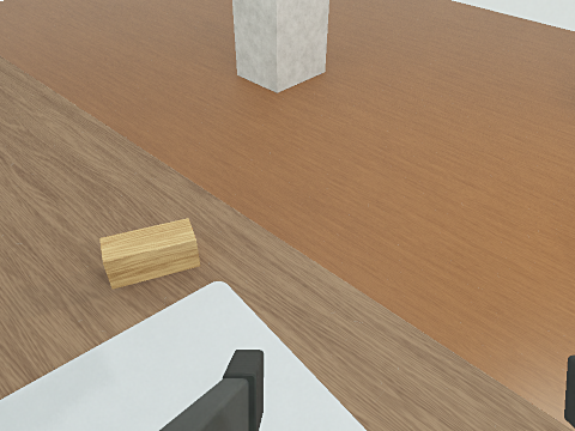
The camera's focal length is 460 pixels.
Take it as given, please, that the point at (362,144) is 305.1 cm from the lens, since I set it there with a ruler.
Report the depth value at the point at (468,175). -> approximately 279 cm
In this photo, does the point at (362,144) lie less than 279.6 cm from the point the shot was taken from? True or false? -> false
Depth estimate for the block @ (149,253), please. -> approximately 67.7 cm
